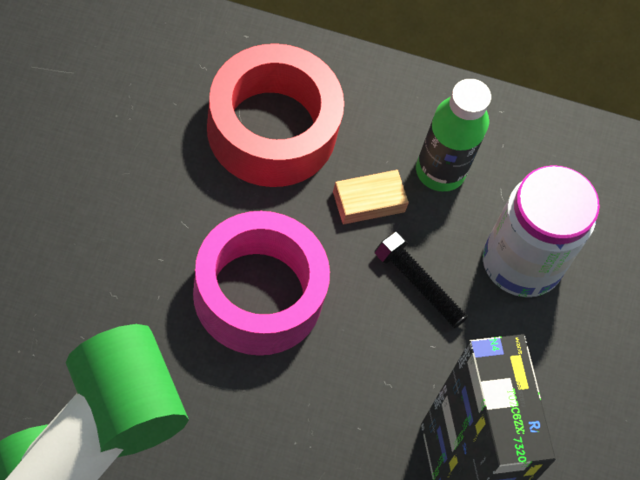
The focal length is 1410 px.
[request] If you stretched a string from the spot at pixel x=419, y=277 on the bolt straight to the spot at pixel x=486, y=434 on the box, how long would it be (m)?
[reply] 0.24 m.
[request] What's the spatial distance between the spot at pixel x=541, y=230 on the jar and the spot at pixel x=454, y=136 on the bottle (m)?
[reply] 0.11 m.
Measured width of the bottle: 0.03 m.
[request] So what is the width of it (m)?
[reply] 0.03 m.
